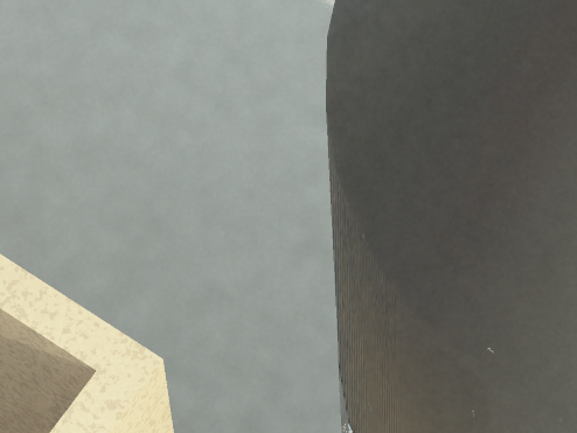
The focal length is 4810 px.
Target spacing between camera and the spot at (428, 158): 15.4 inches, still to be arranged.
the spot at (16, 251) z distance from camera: 29.7 inches.
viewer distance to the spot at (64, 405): 23 inches.
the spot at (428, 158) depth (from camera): 19.3 inches.
